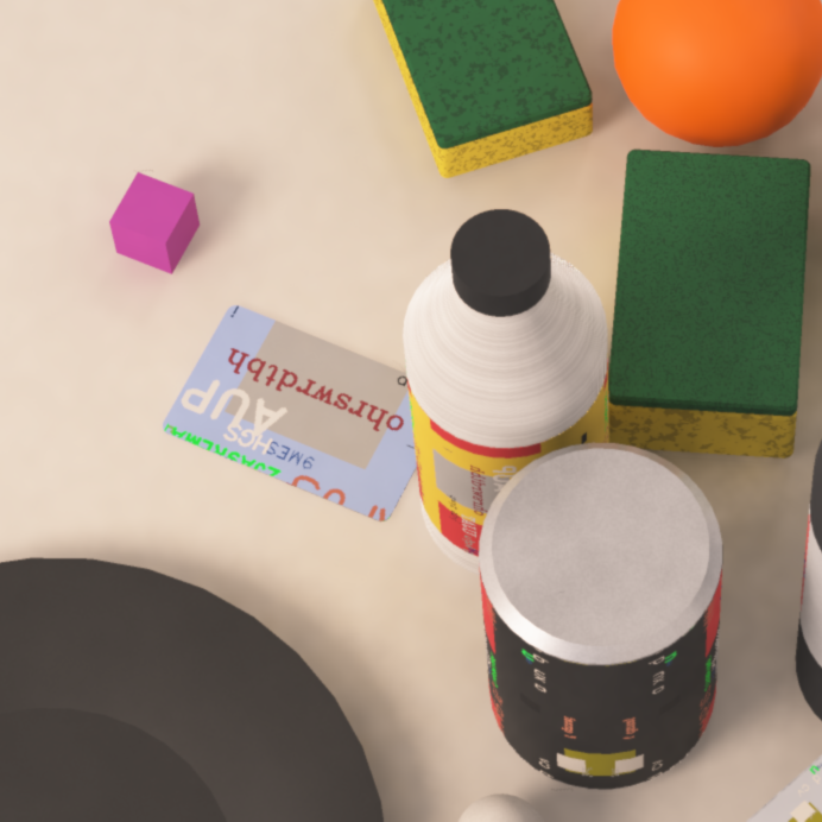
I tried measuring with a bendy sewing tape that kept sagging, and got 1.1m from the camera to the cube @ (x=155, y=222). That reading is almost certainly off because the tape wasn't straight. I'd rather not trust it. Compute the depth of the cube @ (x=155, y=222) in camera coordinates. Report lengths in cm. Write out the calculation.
True span ≈ 2.8 cm
Endpoints: (117, 208), (192, 237)
Apparent span = √((192 − 117)² + (237 − 208)²) = 80 px
Focal length ≈ 3810 px
Distance = focal length × true span ÷ apparent span = 3810 × 2.8 ÷ 80 = 133.3 cm
